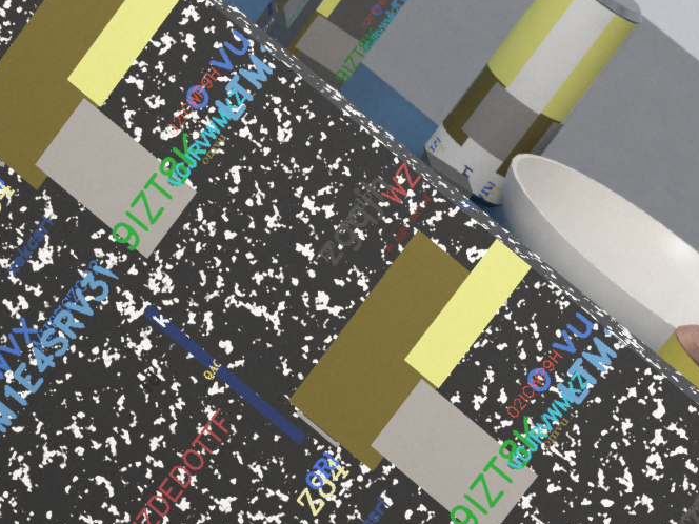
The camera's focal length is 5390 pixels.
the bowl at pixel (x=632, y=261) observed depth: 2.9 metres
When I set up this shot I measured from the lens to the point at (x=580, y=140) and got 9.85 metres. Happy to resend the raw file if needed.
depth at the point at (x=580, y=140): 9.85 metres
